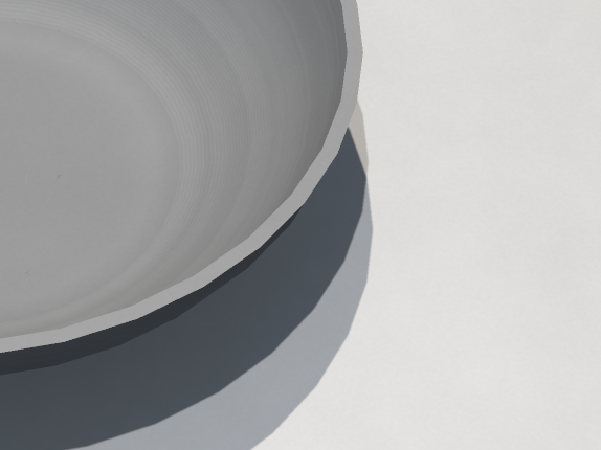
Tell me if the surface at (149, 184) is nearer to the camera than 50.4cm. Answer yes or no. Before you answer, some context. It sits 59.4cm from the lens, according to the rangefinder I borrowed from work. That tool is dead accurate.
no
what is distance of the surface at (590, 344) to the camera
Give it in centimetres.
57.2cm
